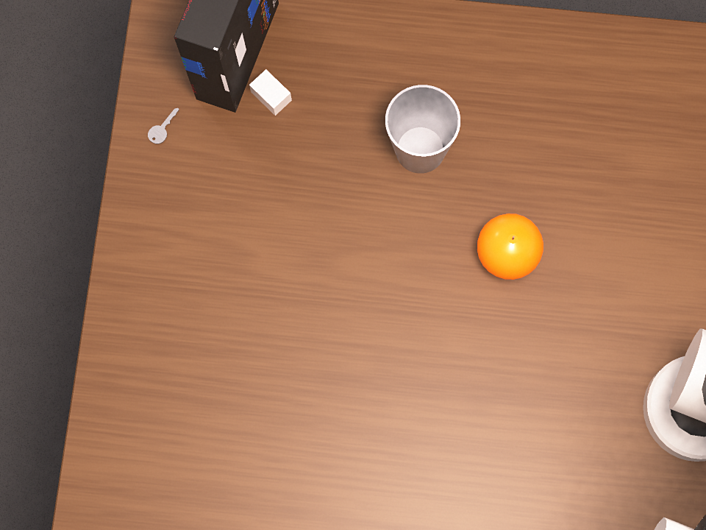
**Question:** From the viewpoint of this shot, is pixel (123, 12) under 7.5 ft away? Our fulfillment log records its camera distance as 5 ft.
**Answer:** yes

